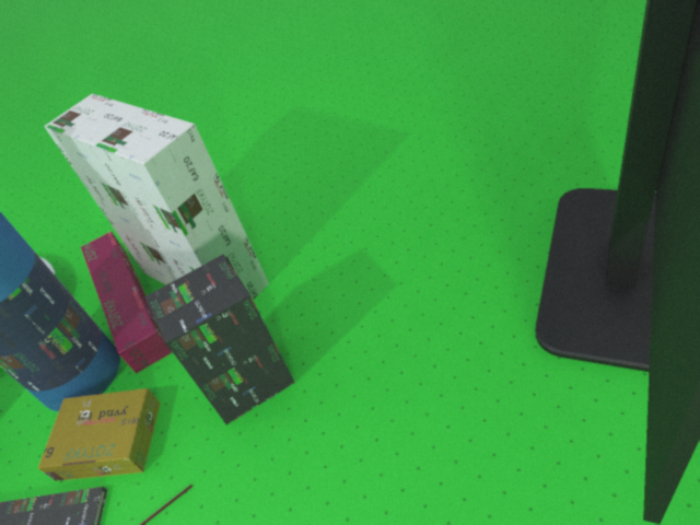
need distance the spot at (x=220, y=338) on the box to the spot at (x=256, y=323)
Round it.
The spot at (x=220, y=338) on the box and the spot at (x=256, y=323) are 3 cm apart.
The spot at (x=220, y=338) on the box and the spot at (x=256, y=323) are 3 cm apart.
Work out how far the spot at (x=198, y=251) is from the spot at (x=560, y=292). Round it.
Straight-line distance, the spot at (x=198, y=251) to the spot at (x=560, y=292): 33 cm.
